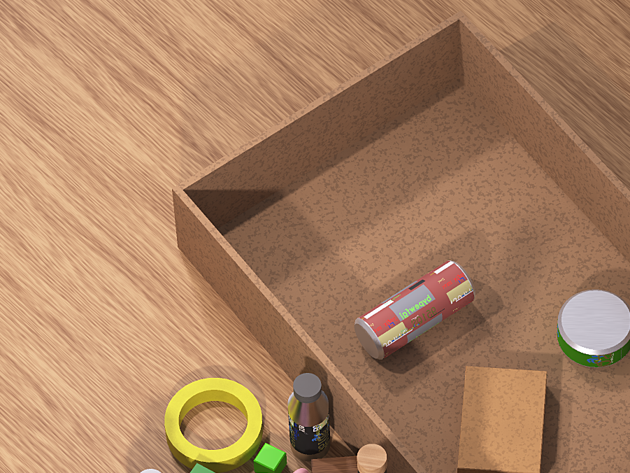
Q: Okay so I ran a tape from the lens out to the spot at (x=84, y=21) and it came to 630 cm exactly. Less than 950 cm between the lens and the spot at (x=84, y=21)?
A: Yes
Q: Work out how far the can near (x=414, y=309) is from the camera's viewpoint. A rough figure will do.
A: Around 592 cm
